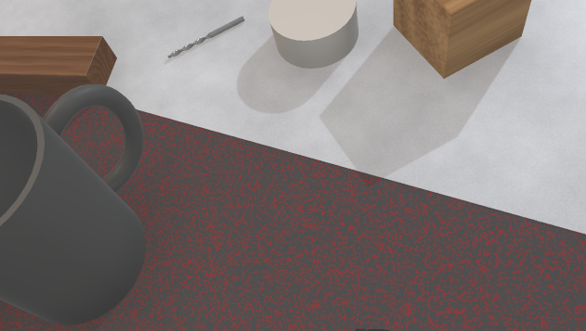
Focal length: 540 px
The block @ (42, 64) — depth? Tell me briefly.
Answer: The camera sees the block @ (42, 64) at a depth of 340 mm.
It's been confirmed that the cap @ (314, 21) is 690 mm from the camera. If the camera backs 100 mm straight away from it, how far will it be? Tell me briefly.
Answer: That comes to 790 mm.
